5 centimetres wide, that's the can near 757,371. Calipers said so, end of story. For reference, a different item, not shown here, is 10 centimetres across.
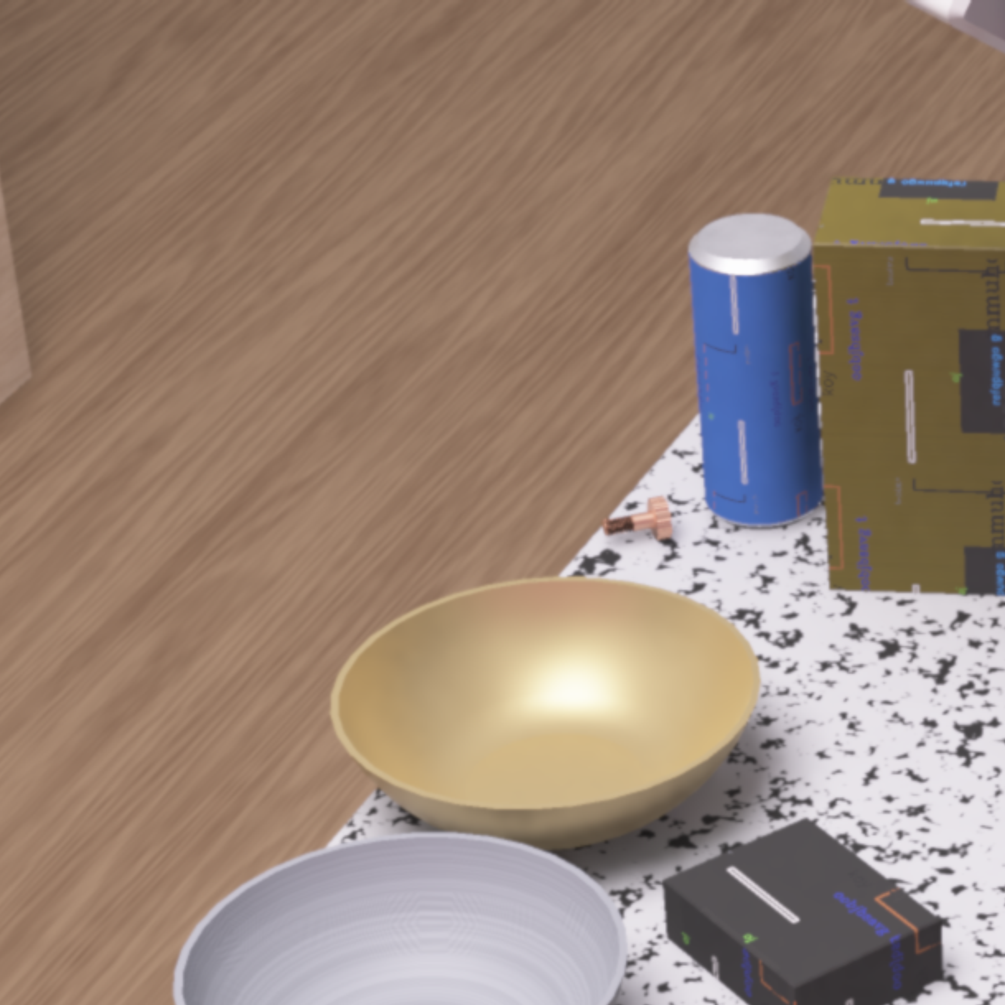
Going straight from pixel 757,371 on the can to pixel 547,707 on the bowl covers 18 centimetres.
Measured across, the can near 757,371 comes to 5 centimetres.
